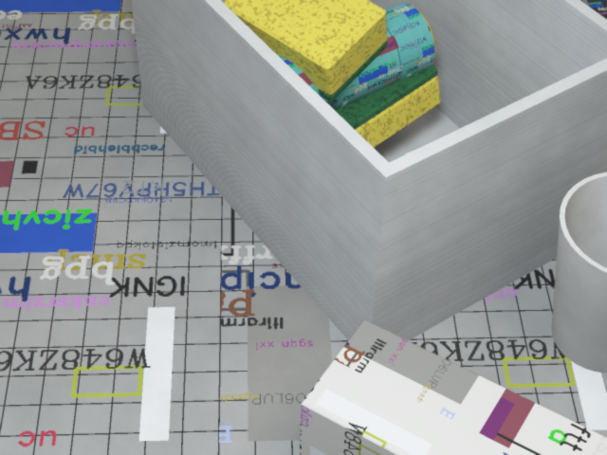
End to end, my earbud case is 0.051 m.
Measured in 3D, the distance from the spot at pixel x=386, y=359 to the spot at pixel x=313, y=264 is 0.113 m.
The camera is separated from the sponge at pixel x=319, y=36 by 0.758 m.
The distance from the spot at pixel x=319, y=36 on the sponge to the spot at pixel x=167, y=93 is 0.151 m.
